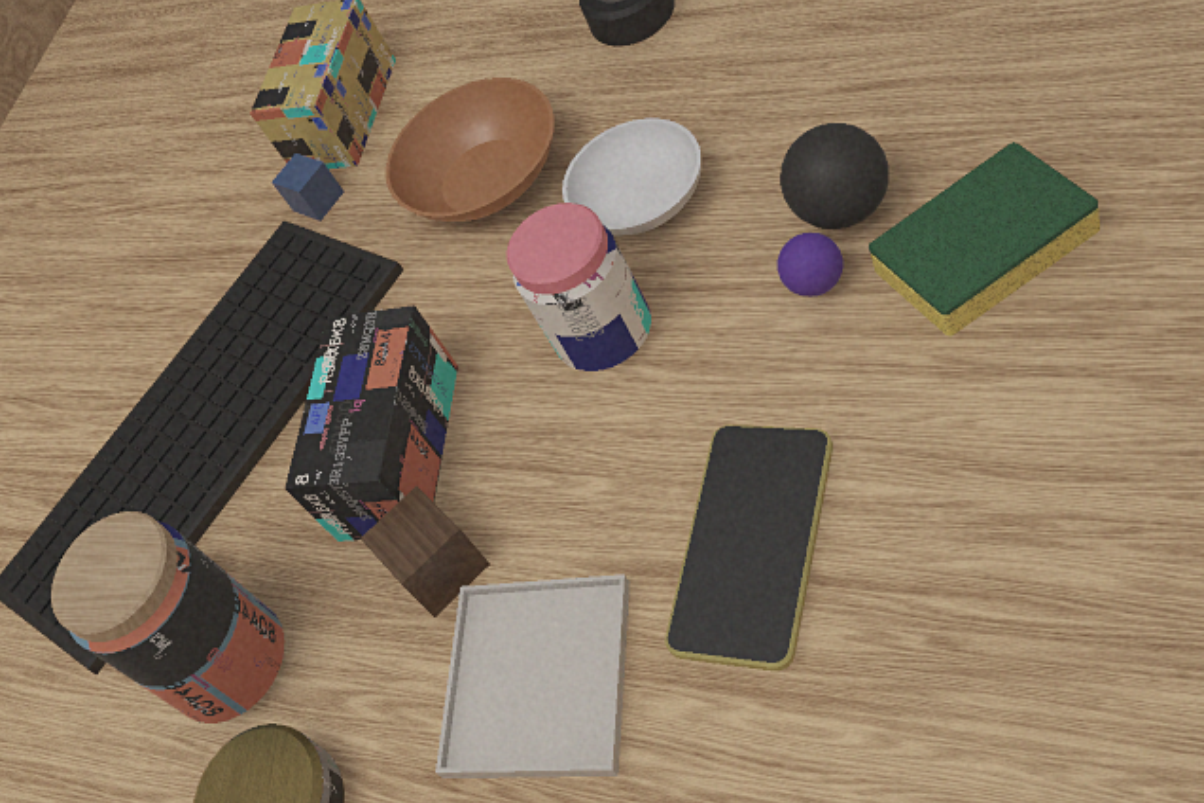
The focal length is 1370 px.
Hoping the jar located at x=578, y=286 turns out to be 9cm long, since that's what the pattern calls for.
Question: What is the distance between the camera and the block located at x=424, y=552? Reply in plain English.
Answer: The camera is 80.8cm from the block located at x=424, y=552.

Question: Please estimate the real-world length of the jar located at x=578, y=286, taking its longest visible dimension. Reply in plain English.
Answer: I'd put the jar located at x=578, y=286 at 11.1cm.

